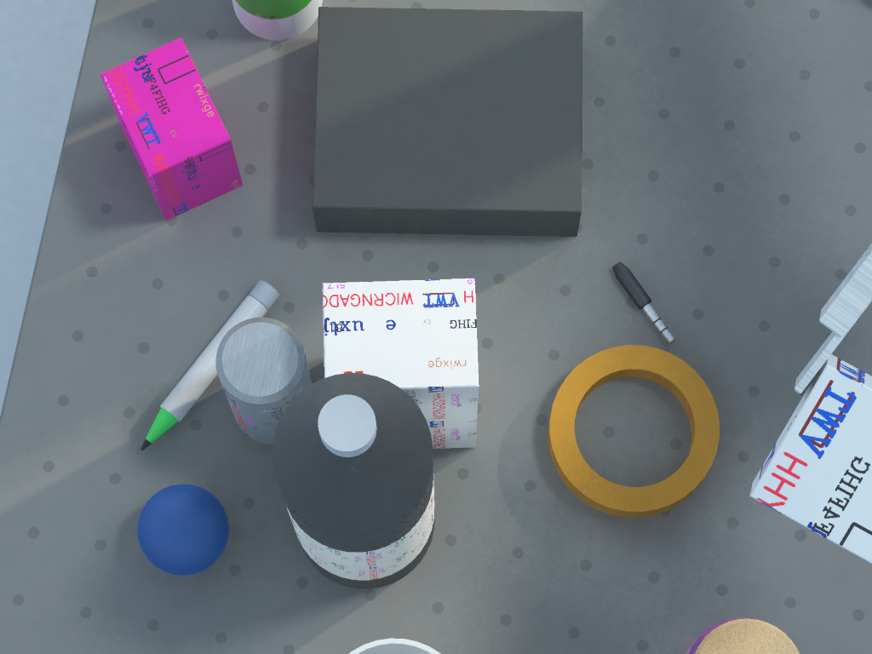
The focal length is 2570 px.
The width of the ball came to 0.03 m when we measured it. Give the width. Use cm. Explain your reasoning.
Physical size ~ 3.0 cm (given)
Answer: 3.0 cm
